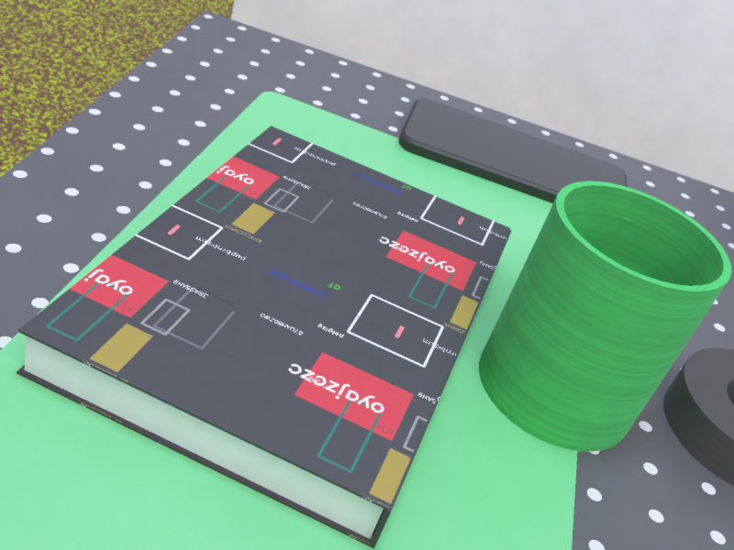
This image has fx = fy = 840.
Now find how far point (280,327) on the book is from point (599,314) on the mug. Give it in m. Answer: 0.114 m
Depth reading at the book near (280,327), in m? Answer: 0.31 m
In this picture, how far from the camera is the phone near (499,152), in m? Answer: 0.509 m
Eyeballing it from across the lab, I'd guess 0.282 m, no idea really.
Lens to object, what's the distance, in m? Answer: 0.509 m
